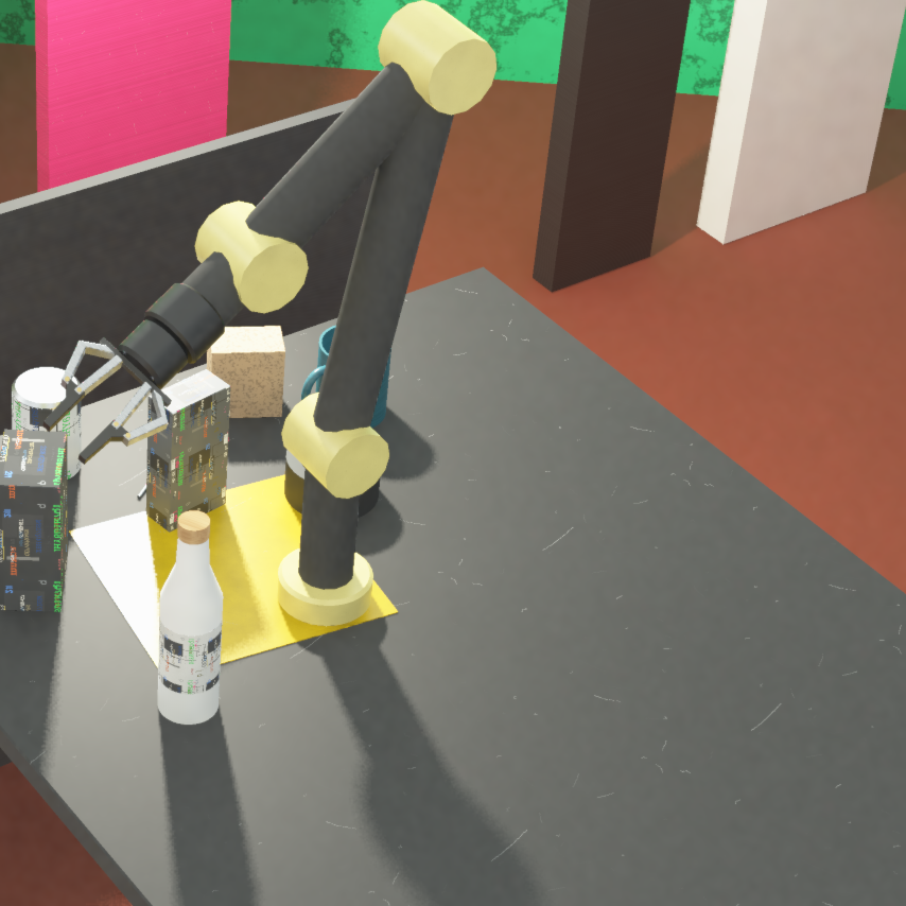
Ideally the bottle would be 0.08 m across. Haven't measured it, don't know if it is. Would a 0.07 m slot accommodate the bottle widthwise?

Yep.

